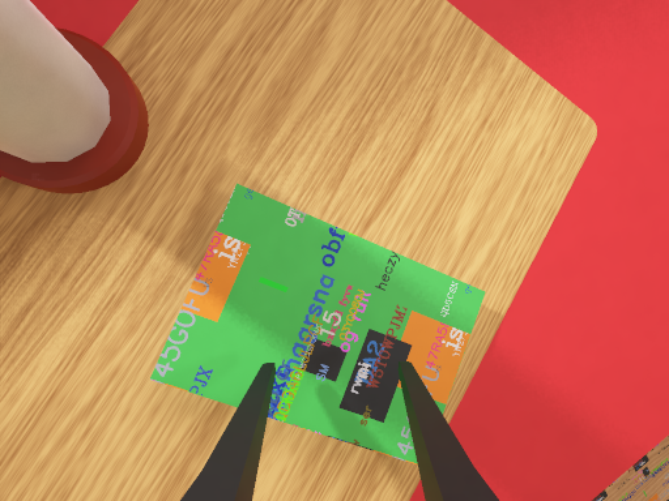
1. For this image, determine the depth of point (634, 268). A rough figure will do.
28 cm.
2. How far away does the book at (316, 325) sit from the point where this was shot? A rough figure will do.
I'd estimate 20 cm.
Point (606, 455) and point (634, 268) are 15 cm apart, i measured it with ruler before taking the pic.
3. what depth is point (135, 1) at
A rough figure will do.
21 cm.
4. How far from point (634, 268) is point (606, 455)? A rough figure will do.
The stated value is 15 cm.
